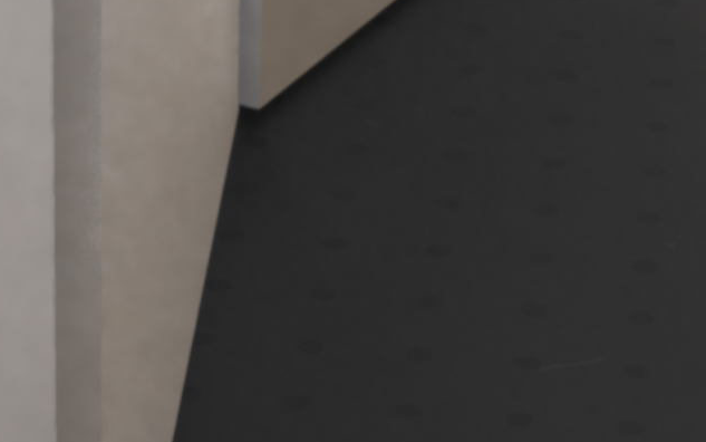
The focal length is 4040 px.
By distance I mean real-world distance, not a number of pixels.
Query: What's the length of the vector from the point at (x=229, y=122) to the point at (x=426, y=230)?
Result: ~2.2 in
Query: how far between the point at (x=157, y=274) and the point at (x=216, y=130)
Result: ~5 in
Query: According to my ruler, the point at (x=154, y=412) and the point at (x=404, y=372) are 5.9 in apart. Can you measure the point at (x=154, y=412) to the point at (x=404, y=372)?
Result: 5.9 in
